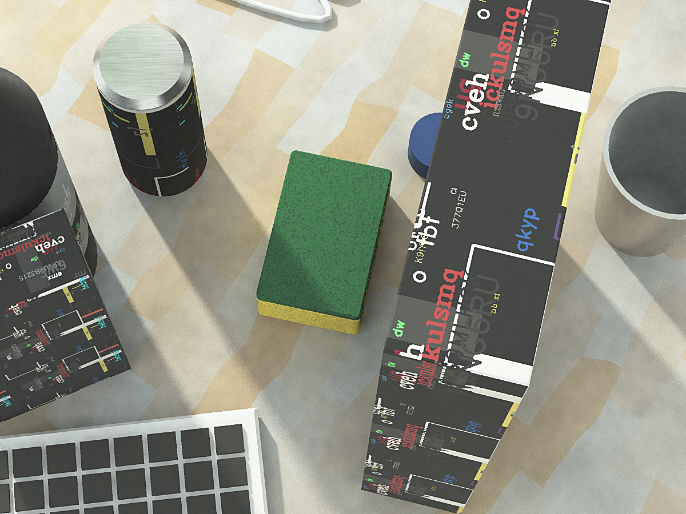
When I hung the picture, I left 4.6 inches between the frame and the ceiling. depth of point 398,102 About 37.5 inches.
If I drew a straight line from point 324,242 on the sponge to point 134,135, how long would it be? About 5 inches.
